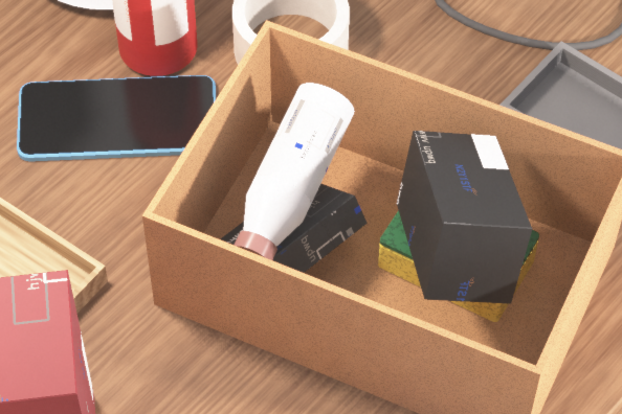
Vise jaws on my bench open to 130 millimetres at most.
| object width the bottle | 44 millimetres |
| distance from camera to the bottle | 1254 millimetres |
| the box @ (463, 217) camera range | 1182 millimetres |
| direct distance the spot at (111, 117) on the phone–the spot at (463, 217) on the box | 358 millimetres |
